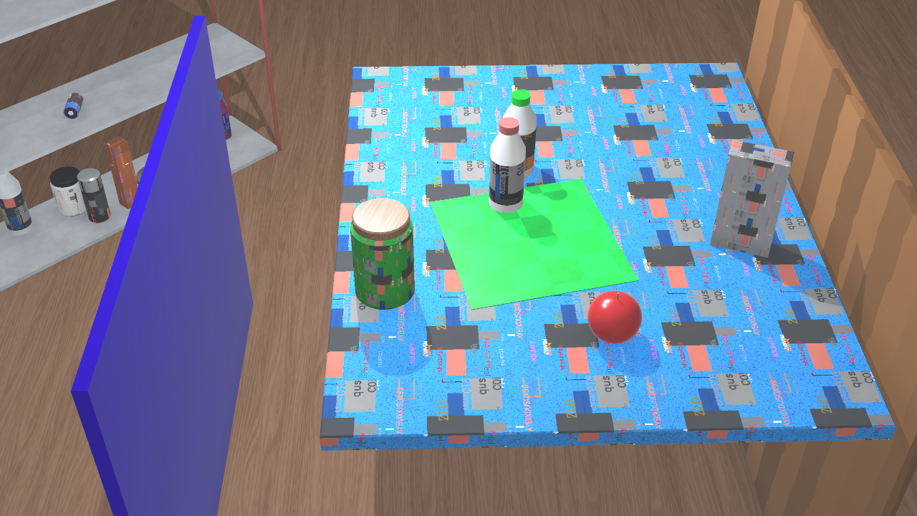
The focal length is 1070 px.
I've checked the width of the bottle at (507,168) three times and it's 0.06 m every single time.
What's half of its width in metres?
0.03 m
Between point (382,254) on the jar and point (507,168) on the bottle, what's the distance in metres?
approx. 0.33 m
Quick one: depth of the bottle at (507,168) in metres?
approx. 1.87 m
